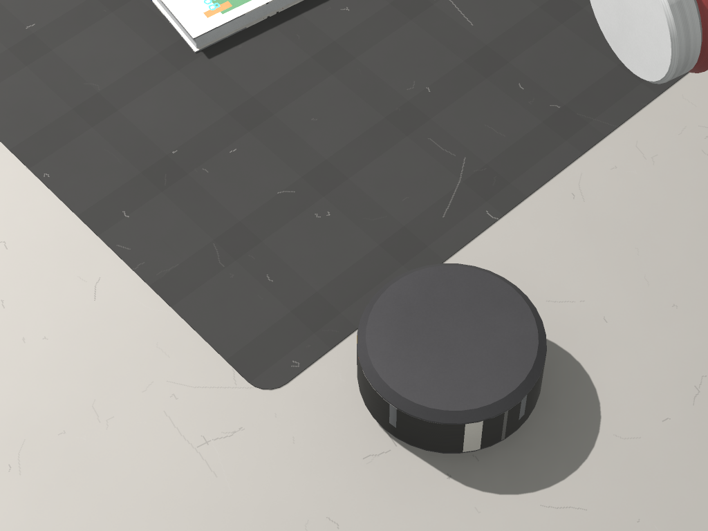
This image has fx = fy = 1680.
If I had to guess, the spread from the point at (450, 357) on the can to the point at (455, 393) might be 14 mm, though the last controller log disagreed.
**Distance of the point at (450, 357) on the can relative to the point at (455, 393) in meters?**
0.018 m

